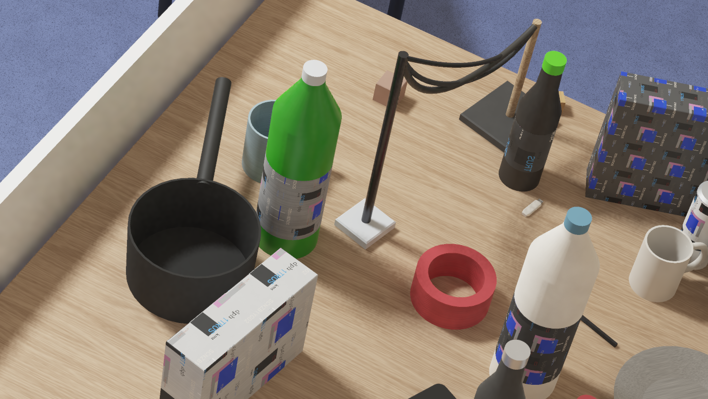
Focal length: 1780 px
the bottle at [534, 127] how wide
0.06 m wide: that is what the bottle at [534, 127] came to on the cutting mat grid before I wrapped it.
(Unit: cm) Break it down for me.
Actual size ≈ 6.0 cm (from the question)
Answer: 6.0 cm
